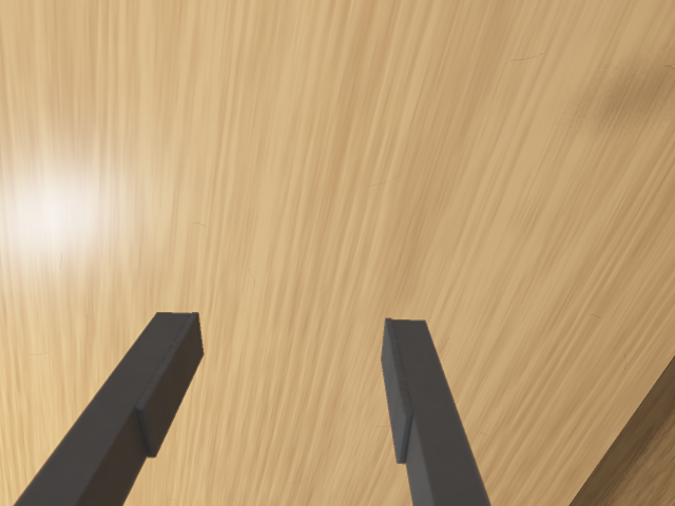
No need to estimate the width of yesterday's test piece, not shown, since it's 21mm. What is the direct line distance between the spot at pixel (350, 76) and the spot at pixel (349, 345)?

160mm

